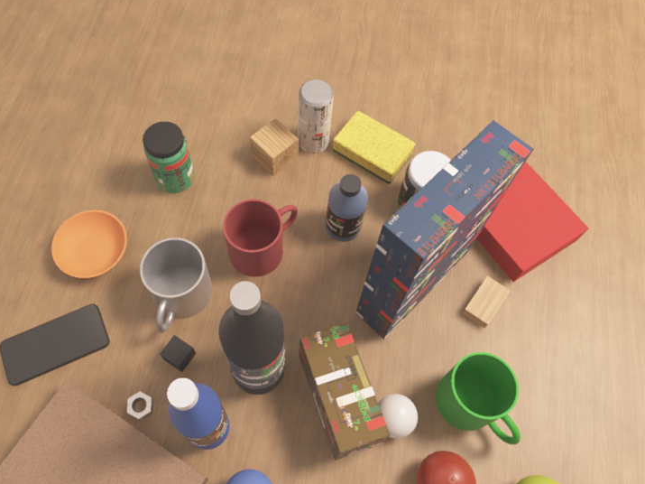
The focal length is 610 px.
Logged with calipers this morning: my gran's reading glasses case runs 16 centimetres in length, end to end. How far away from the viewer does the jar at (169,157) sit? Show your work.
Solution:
Physical span ≈ 6.1 cm
Edges: (149, 163), (188, 150)
Apparent span = √((188 − 149)² + (163 − 150)²) = 41 px
Distance = focal length × physical span / apparent span = 610 × 6.1 / 41 = 90.8 cm
